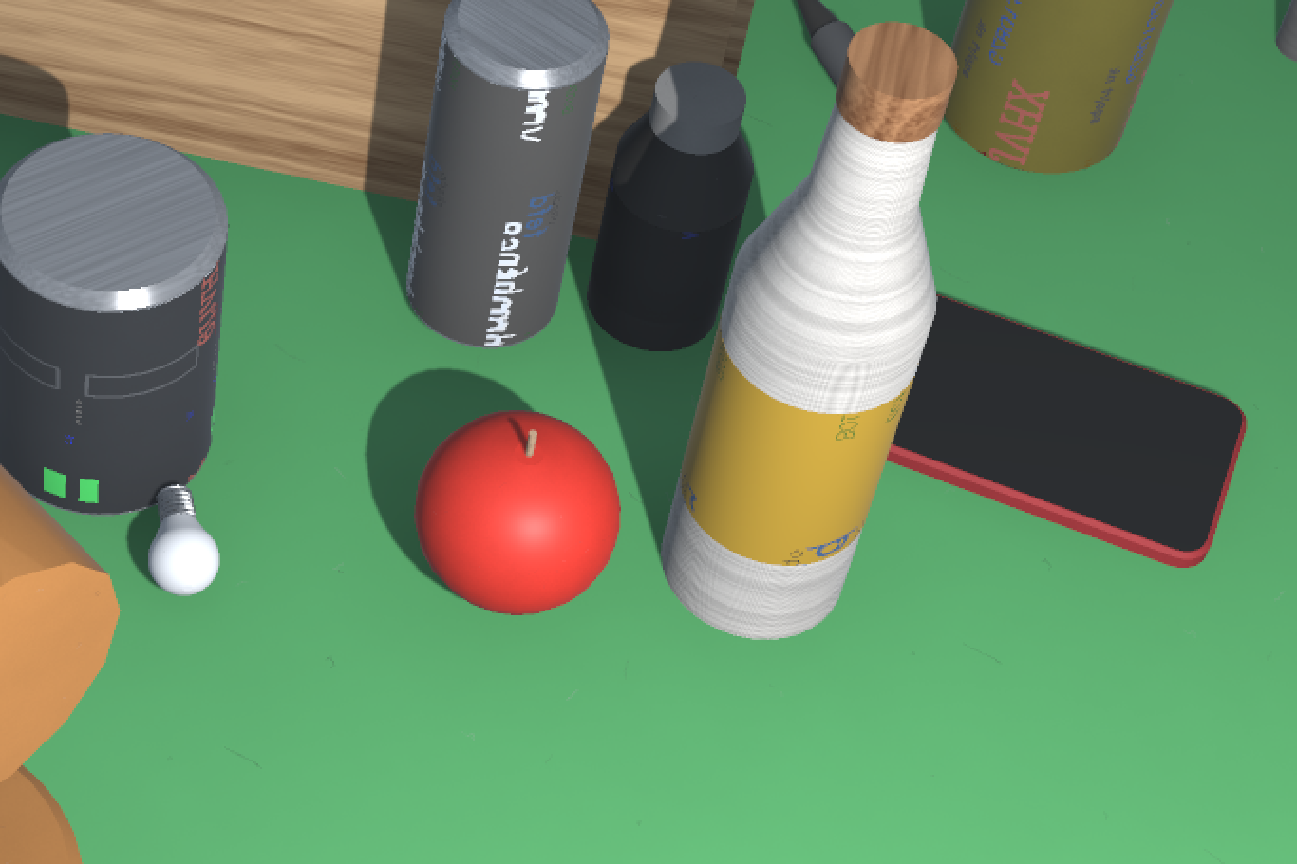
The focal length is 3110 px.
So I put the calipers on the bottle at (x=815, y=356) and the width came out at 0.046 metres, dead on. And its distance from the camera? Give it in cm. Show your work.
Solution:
Actual size = 4.6 cm, as given
Edge pixels: (725, 297), (918, 361)
Size in pixels = √((918 − 725)² + (361 − 297)²) = 203 px
Distance from the camera = focal length × actual size ÷ size in pixels = 3110 × 4.6 ÷ 203 = 70.5 cm
